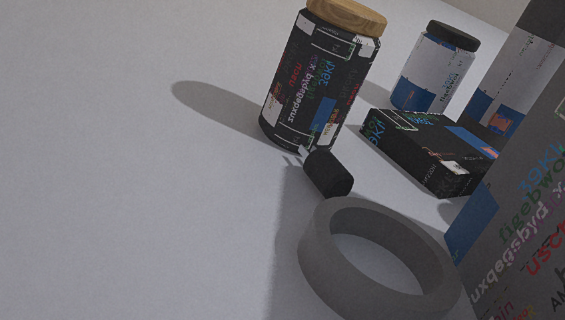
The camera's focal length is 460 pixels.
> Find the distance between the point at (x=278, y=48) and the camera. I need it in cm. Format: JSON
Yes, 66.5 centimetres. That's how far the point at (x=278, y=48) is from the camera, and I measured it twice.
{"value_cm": 66.5}
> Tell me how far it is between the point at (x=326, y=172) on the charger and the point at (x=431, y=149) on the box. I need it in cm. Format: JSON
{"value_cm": 14.9}
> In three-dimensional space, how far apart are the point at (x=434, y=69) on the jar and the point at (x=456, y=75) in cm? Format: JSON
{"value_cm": 3.1}
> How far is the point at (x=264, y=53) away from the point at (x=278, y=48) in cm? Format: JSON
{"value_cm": 5.3}
